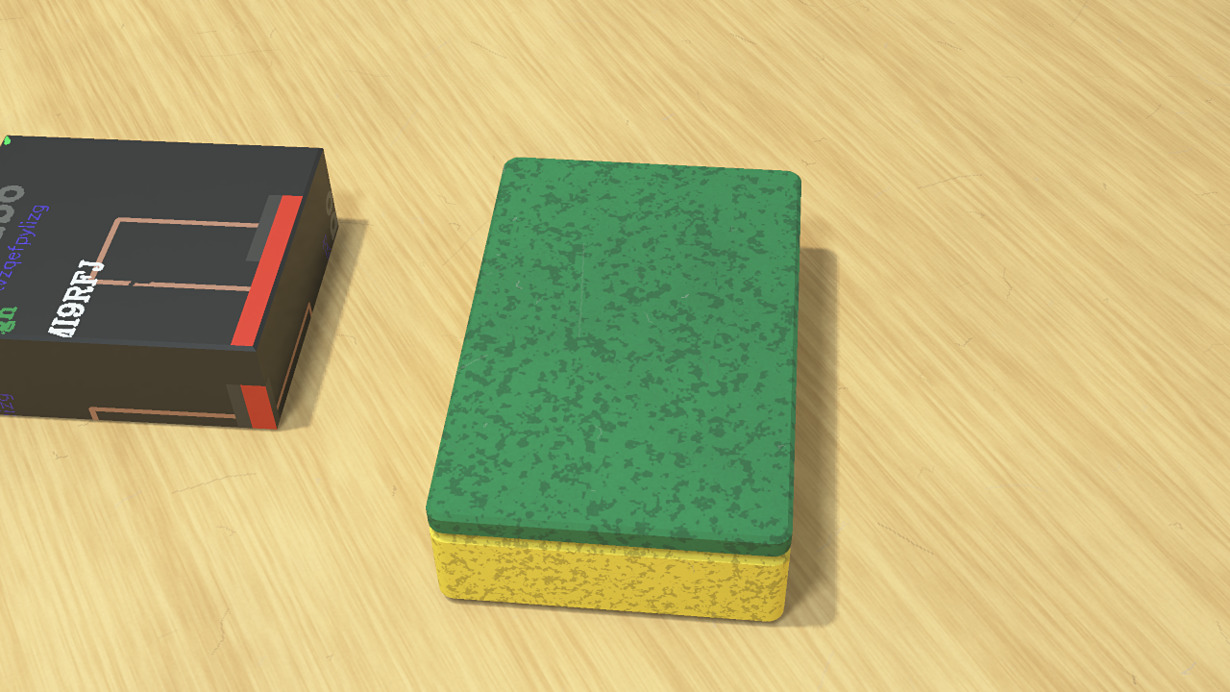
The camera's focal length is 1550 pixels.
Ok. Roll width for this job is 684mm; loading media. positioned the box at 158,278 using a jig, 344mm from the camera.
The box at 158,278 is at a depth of 344mm.
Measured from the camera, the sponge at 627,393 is 316mm away.
